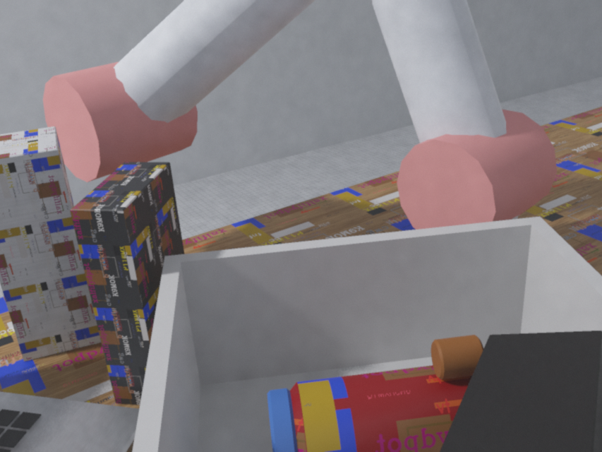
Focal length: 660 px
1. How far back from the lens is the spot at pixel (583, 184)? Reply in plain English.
In camera coordinates, the spot at pixel (583, 184) has a depth of 0.877m.
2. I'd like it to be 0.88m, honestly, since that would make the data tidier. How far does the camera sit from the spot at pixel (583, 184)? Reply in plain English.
The range from the camera to the spot at pixel (583, 184) is 0.877m.
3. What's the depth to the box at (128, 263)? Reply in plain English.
The scene depth at the box at (128, 263) is 0.476m.
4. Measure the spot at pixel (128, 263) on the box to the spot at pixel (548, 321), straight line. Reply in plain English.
A straight line from the spot at pixel (128, 263) on the box to the spot at pixel (548, 321) would be 0.32m long.
